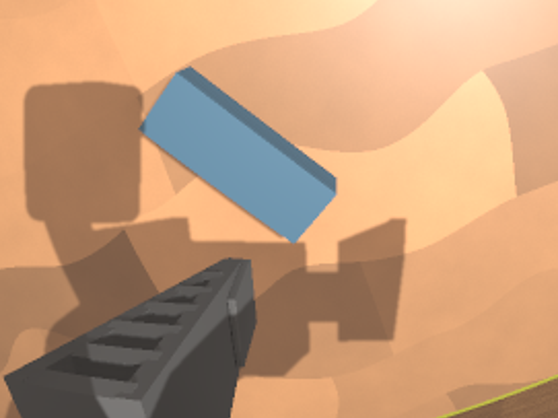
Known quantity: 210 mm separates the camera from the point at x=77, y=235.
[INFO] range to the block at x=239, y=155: 171 mm
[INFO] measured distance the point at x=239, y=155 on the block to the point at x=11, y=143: 105 mm
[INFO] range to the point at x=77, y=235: 210 mm
